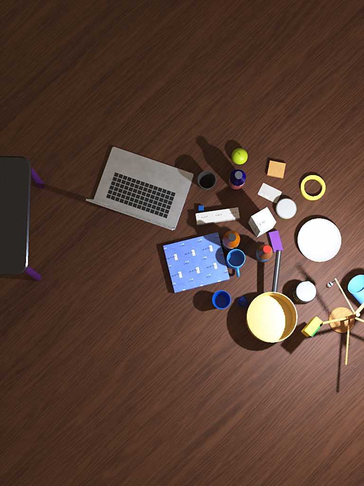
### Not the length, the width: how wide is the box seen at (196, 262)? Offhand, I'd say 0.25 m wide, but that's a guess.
I'd say 0.23 m.

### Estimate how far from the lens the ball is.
I'd say 4.36 m.

